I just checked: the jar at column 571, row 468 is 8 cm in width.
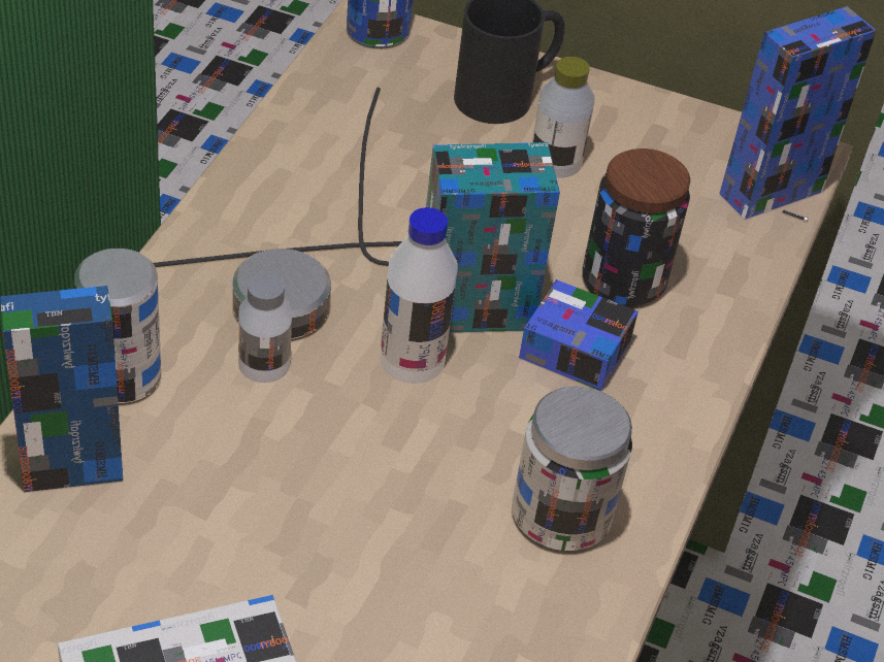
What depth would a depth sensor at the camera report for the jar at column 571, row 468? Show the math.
True size = 8.0 cm (given)
Edges: (521, 455), (622, 481)
Apparent size = √((622 − 521)² + (481 − 455)²) = 104 px
Focal length ≈ 1740 px
Distance = focal length × true size / apparent size = 1740 × 8.0 / 104 = 133.8 cm
